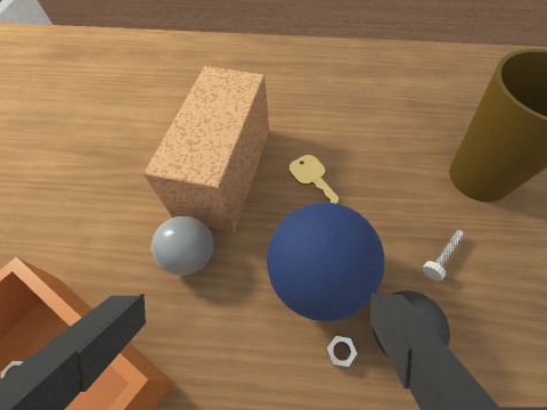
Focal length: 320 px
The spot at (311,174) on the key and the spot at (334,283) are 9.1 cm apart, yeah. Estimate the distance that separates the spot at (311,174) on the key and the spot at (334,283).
9.1 cm
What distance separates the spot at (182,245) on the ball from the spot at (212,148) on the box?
4.6 cm
